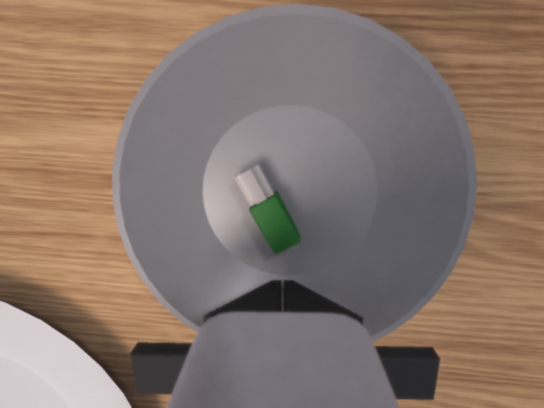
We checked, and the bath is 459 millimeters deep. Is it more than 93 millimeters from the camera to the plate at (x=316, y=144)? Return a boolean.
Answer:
true
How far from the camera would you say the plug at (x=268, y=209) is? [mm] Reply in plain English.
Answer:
In camera coordinates, the plug at (x=268, y=209) has a depth of 133 millimeters.
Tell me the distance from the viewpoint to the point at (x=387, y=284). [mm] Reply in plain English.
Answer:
In camera coordinates, the point at (x=387, y=284) has a depth of 139 millimeters.
